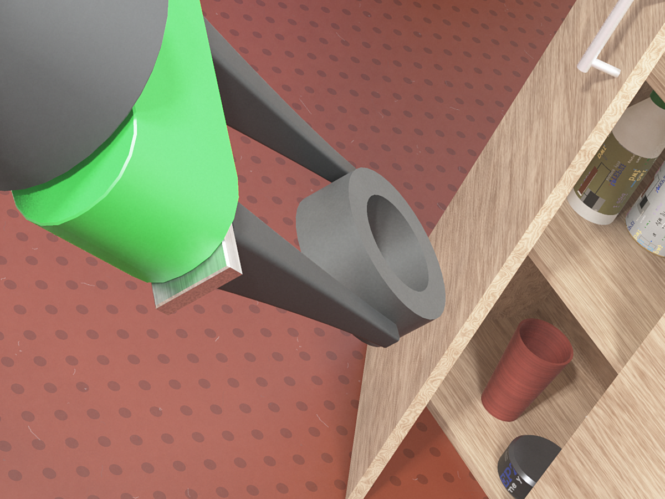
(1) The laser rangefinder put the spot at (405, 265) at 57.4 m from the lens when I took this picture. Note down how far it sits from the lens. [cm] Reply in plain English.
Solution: I think there's been a mix-up: it looks like 57.4 cm, not 57.4 m.
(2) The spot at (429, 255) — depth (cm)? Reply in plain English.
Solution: Roughly 57.5 cm from the viewpoint.
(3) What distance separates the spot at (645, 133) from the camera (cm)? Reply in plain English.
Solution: Maybe 199.2 cm.
